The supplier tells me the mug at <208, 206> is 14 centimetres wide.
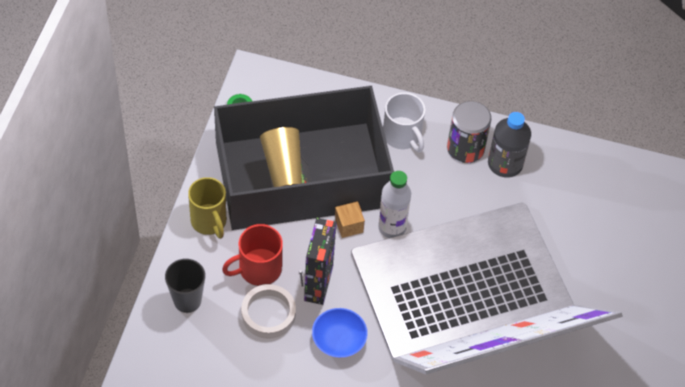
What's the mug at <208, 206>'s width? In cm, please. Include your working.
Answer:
Physical span ≈ 14.0 cm (as stated)
So the width is 14.0 cm.
